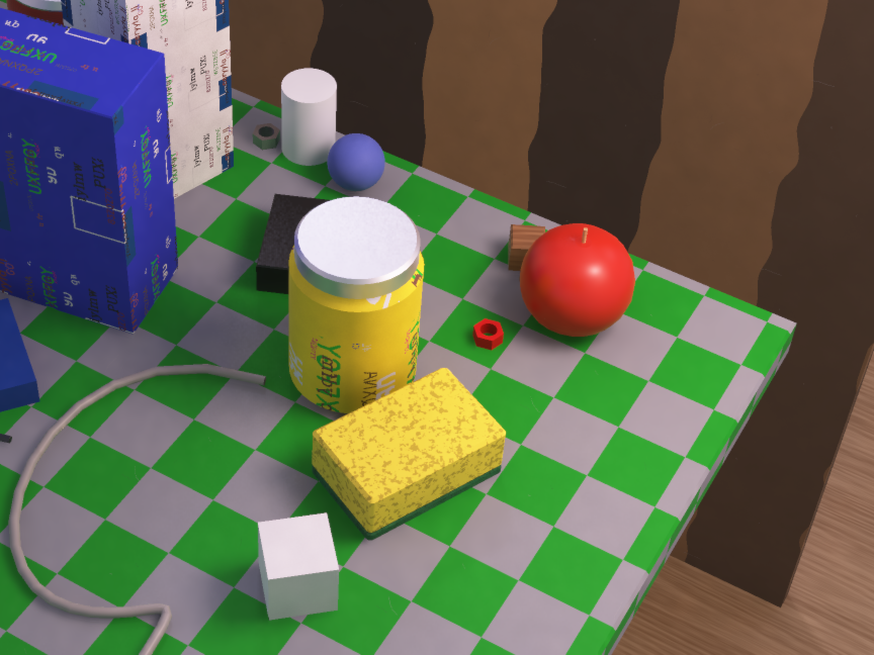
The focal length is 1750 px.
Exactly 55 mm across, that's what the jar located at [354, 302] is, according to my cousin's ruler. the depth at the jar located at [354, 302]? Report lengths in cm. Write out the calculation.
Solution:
Real size = 5.5 cm (as stated)
Opposite edges: (288, 305), (420, 305)
Size in the image = 420 - 288 = 132 px
Depth = focal length * real size / size in the image = 1750 * 5.5 / 132 = 72.9 cm
